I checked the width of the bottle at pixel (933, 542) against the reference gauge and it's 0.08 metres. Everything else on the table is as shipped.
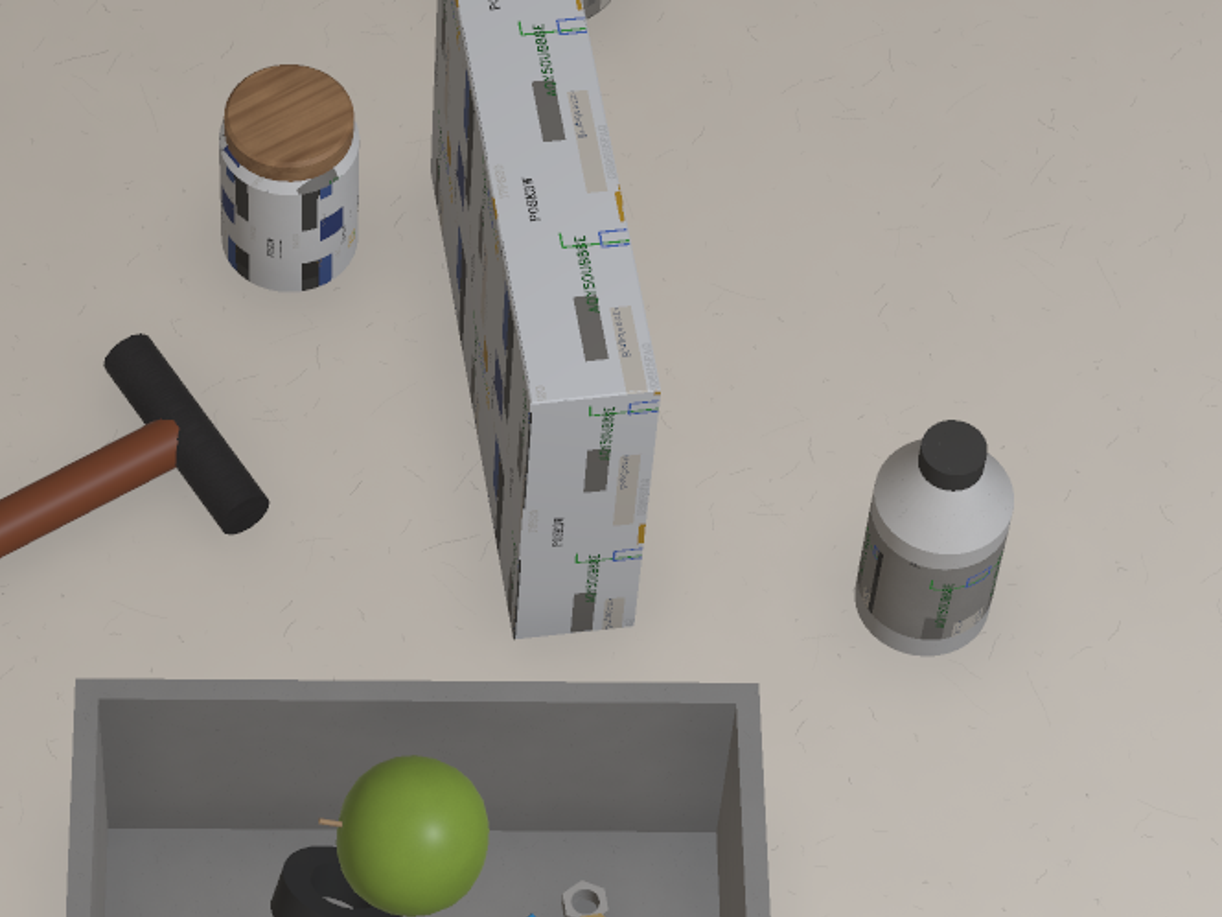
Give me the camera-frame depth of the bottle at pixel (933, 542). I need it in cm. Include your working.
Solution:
True size ≈ 8.0 cm (given)
Opposite edges: (866, 524), (1002, 551)
Apparent size = √((1002 - 866)² + (551 - 524)²) = 139 px
Focal length ≈ 4670 px
Depth = focal length × true size / apparent size = 4670 × 8.0 / 139 = 268.8 cm
